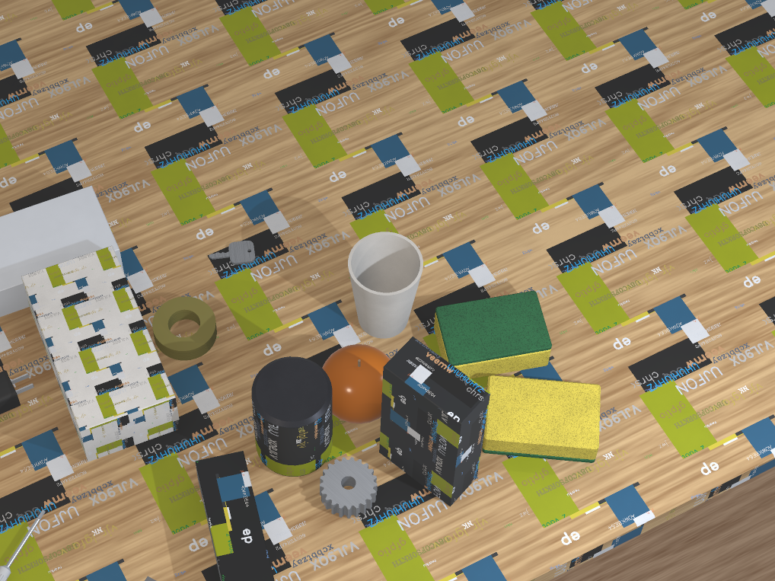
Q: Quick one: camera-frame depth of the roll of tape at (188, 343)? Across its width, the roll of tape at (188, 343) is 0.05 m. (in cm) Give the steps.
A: Real size = 5.0 cm (from the question)
Edge pixels: (153, 333), (215, 324)
Size in pixels = sqrt((215 - 153)^2 + (333 - 324)^2) = 63 px
Focal length ≈ 1770 px
Distance from the camera = focal length * real size / size in pixels = 1770 * 5.0 / 63 = 140.5 cm
